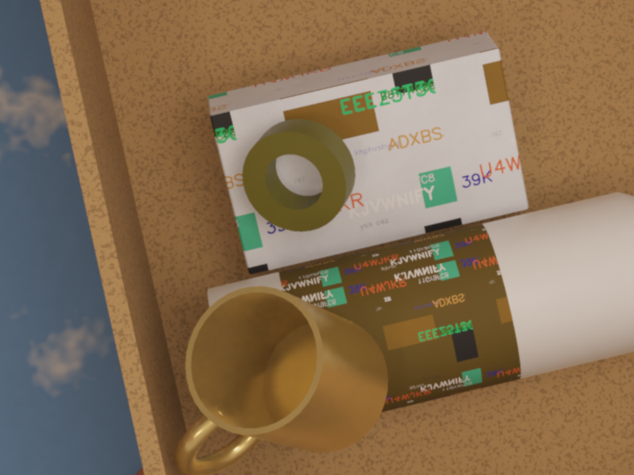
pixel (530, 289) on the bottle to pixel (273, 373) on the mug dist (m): 0.142
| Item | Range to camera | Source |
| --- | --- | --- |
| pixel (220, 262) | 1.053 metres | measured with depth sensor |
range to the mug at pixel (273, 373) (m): 0.951
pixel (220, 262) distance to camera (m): 1.053
